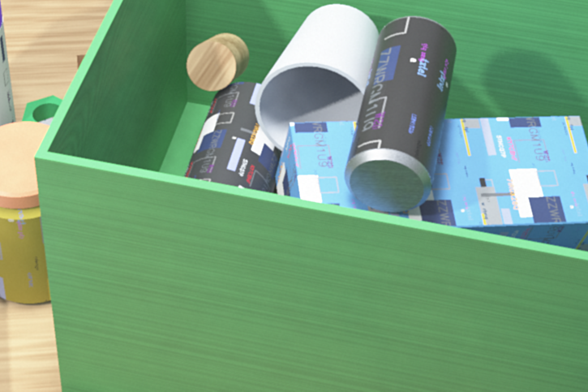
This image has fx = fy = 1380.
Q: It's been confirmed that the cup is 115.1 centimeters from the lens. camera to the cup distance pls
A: 115.1 centimeters.
